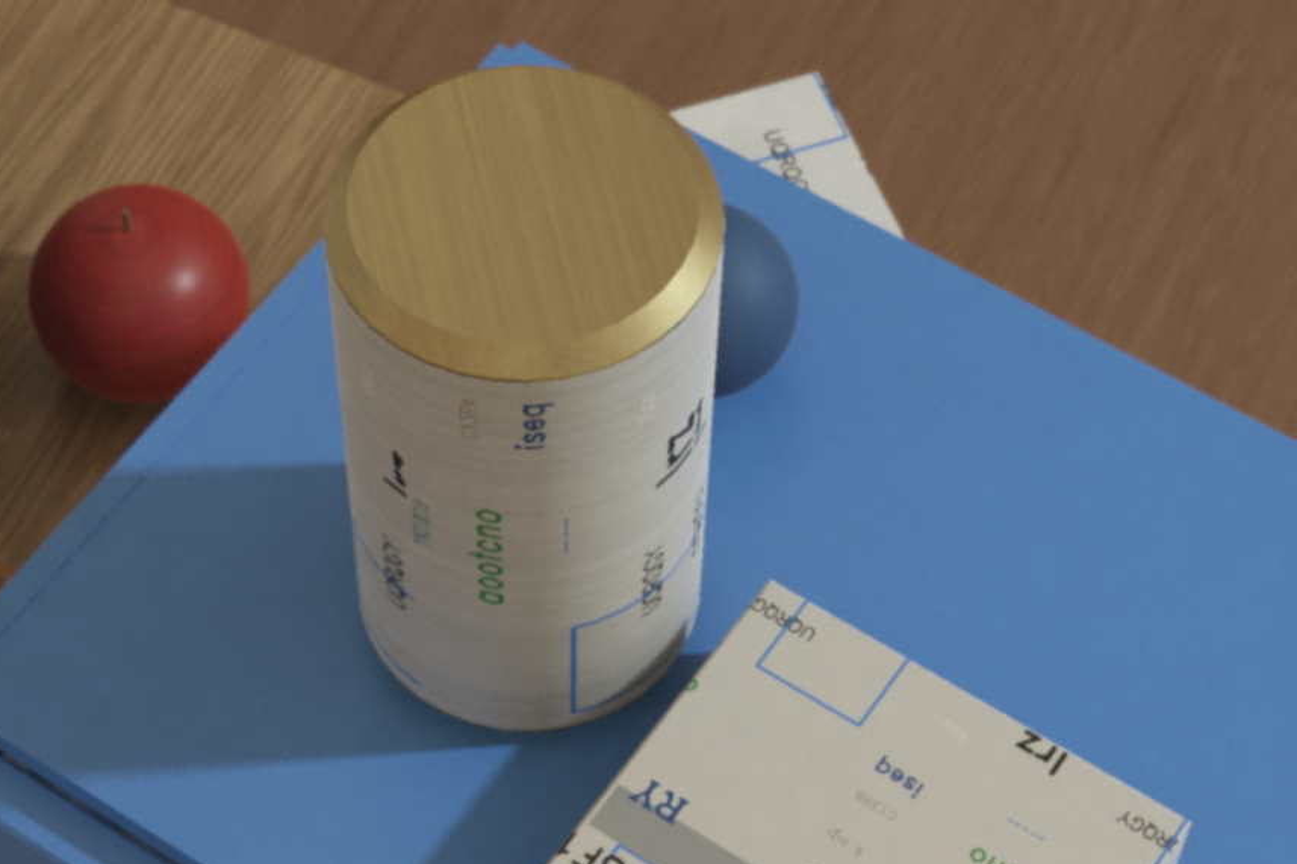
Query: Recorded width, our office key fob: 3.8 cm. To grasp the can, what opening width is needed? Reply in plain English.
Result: Looks like 6.4 cm.
